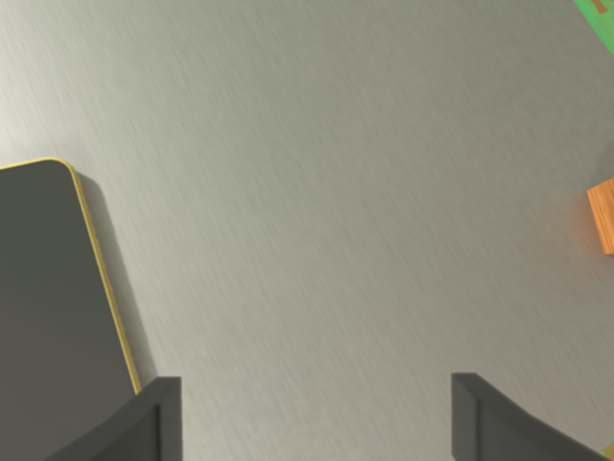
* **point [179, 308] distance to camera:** 21 cm.
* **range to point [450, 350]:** 24 cm.
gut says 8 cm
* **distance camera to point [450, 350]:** 24 cm.
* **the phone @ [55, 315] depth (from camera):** 19 cm.
